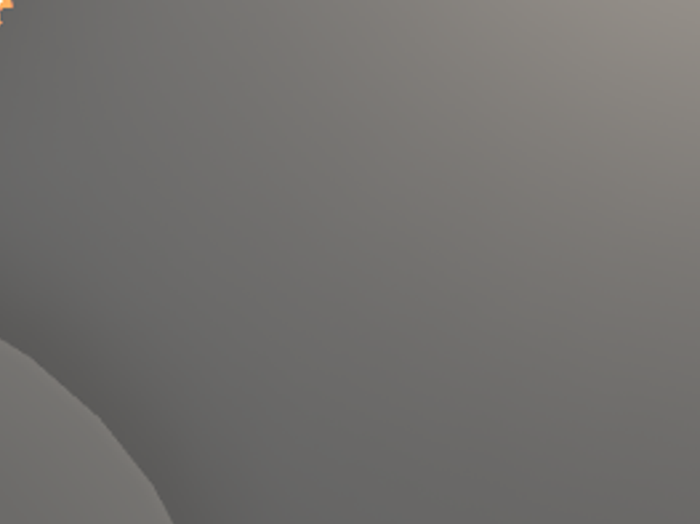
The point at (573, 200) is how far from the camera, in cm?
approx. 28.1 centimeters
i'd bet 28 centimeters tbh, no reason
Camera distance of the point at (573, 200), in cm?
approx. 28.1 centimeters
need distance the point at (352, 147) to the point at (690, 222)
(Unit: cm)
approx. 8.1 centimeters
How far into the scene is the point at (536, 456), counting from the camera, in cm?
approx. 30.4 centimeters
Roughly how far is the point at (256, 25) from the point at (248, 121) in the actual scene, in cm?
approx. 2.1 centimeters
